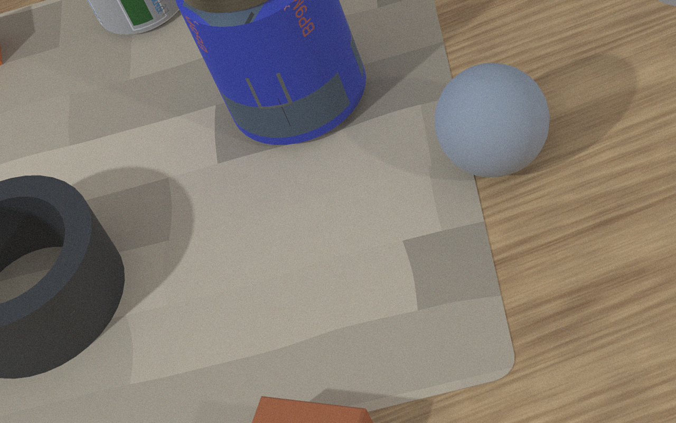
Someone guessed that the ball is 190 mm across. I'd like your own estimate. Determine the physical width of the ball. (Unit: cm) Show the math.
Depth ≈ 76.5 cm
Edge pixels: (434, 120), (549, 120)
Size in the image = 549 − 434 = 115 px
Focal length ≈ 1430 px
Physical size = depth × size in the image / focal length = 76.5 × 115 / 1430 = 6.2 cm
